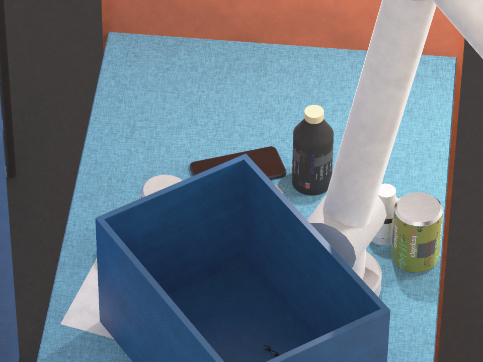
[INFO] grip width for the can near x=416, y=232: 0.07 meters.
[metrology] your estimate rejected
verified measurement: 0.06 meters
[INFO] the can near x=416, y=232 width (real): 0.06 meters.
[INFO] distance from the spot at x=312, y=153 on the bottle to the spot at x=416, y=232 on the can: 0.19 meters.
